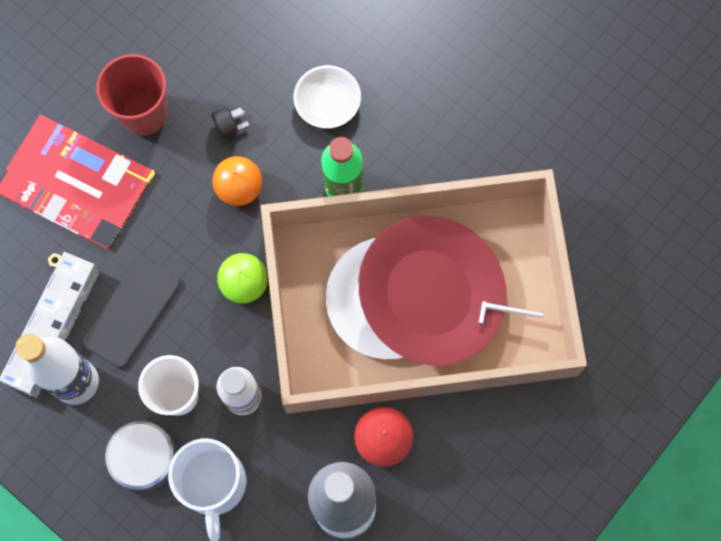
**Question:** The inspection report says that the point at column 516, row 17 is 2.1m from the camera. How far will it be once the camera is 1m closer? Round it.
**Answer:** 1.1m

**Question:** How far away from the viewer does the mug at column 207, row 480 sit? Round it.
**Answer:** approx. 1.9m

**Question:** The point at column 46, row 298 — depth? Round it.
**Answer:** approx. 1.9m

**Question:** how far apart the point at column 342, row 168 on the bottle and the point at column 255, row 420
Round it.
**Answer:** approx. 0.4m

